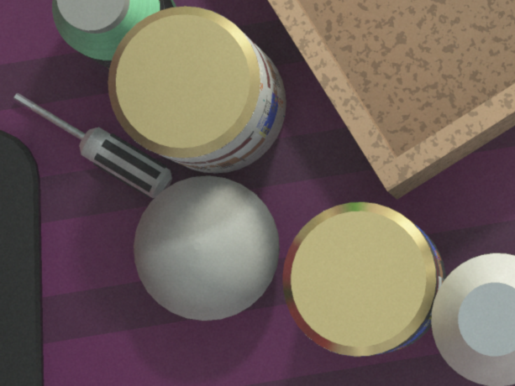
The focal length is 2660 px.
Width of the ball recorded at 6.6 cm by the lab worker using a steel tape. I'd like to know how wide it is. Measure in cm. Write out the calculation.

Real size: about 6.6 cm (your figure)
So the width is 6.6 cm.
